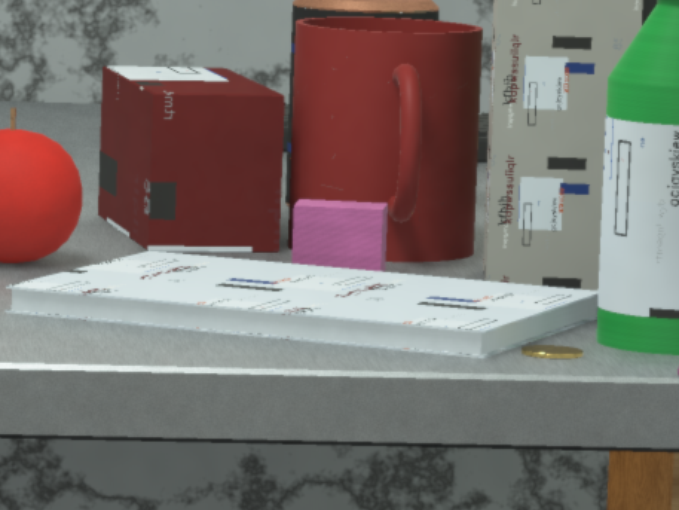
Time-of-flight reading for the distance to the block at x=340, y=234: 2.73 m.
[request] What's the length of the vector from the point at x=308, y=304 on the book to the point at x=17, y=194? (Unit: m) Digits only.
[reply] 0.26
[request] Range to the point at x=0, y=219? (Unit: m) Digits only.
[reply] 2.72
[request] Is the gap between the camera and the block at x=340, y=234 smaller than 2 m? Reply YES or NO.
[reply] NO
